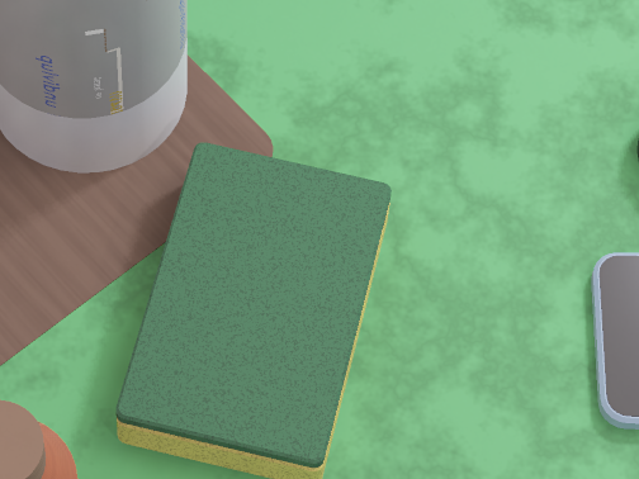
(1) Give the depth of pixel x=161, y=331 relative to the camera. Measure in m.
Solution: around 0.857 m
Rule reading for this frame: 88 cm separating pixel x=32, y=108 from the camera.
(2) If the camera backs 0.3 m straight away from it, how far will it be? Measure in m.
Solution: 1.18 m
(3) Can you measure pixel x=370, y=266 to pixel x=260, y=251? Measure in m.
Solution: around 0.04 m
